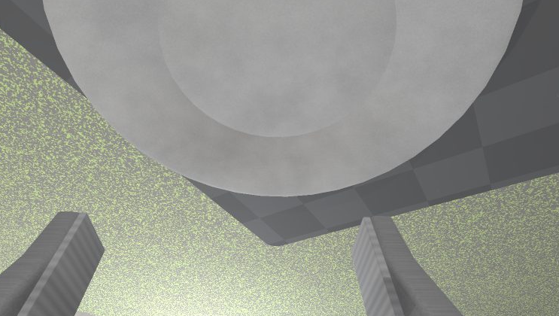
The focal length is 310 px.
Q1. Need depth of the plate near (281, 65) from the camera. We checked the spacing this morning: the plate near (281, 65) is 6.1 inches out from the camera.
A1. 6.1 inches

